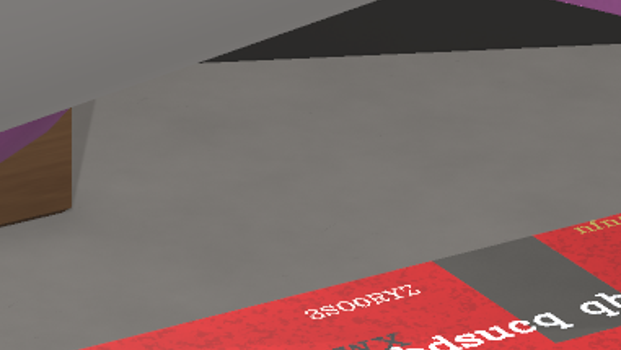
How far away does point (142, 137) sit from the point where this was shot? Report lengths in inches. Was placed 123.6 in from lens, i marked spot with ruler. 123.6 in.
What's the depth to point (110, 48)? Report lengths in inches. About 39.1 in.
